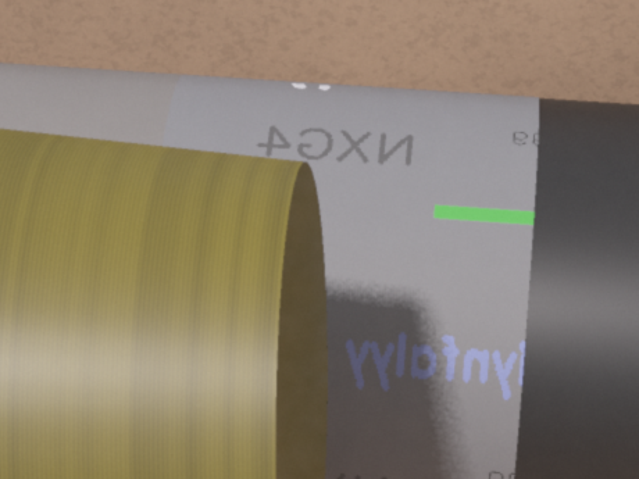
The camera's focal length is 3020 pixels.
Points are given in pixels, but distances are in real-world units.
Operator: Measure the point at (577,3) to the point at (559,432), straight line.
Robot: 7.2 centimeters.
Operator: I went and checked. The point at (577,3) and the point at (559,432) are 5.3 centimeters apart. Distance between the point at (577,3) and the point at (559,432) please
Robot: 5.3 centimeters.
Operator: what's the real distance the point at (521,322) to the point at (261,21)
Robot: 5.5 centimeters.
